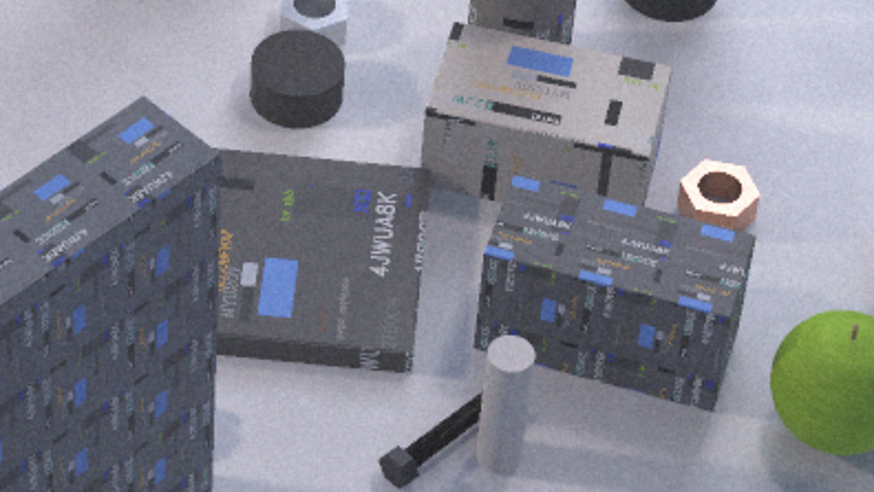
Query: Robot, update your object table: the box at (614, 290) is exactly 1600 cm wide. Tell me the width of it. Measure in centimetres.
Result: It looks closer to 14 cm, so I'd double-check that 1600 cm.
